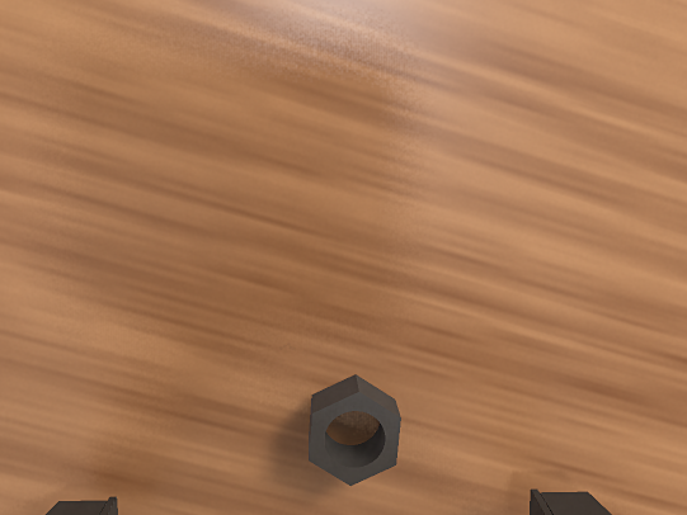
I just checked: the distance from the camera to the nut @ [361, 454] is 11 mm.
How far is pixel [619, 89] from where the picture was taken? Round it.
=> 10 centimetres
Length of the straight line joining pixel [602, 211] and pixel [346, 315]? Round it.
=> 4 centimetres
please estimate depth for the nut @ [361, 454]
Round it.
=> About 11 centimetres, going by the photo. Is 11 mm a typo?
